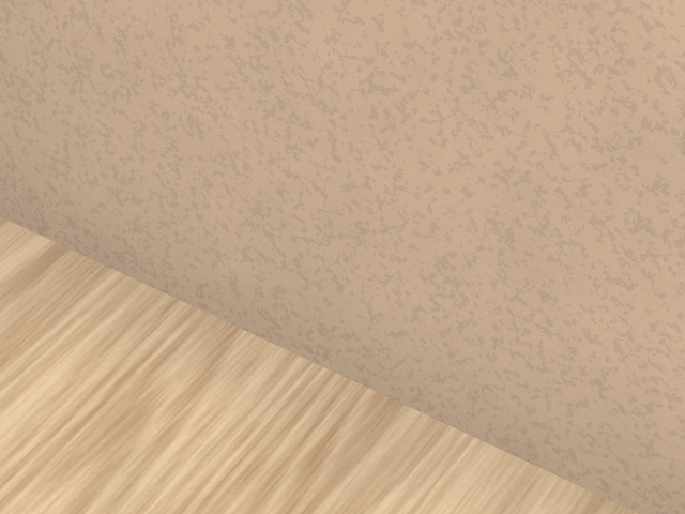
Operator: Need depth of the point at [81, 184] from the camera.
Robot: 19.4 inches
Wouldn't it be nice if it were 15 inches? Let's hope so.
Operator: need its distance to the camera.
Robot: 19.4 inches
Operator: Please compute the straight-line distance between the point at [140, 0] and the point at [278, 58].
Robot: 1.5 inches
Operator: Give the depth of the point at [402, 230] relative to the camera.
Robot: 17.1 inches
